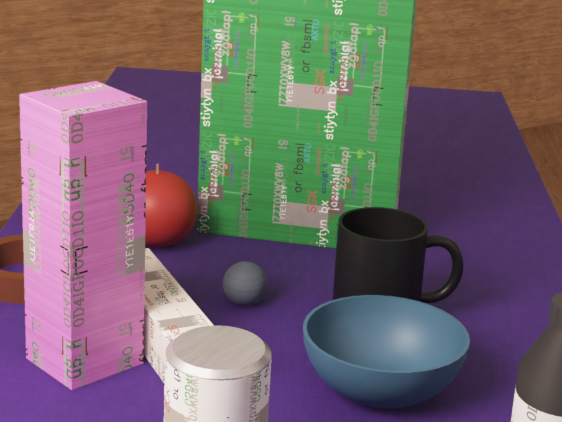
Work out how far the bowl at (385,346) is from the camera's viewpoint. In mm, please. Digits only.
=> 985
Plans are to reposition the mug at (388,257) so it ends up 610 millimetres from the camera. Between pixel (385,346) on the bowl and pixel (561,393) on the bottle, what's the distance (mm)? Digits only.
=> 268
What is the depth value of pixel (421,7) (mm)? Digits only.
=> 4058
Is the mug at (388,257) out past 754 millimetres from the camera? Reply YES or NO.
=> YES.
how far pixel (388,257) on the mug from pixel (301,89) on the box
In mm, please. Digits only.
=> 232
